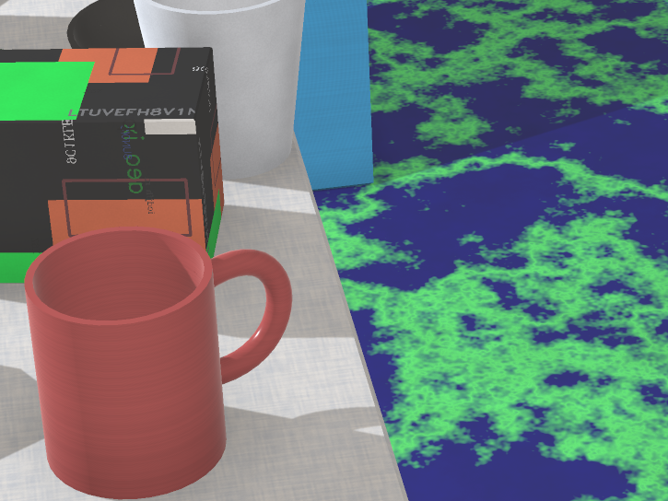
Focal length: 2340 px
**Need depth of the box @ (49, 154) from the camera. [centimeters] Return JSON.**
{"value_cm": 94.7}

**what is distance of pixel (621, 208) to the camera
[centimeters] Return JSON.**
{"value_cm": 244.2}

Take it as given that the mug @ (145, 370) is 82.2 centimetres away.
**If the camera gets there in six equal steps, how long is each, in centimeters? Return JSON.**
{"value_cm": 13.7}

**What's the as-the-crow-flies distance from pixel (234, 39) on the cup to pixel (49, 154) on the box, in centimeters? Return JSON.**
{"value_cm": 10.6}

